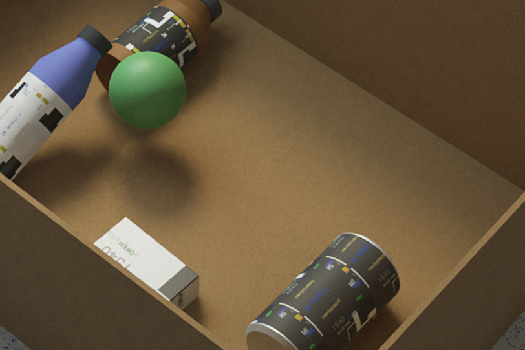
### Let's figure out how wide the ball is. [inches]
about 2.6 inches

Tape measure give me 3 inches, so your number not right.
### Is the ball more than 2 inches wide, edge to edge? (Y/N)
Y

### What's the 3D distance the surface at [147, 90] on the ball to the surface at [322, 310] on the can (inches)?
about 11.2 inches

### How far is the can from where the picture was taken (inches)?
about 52.9 inches

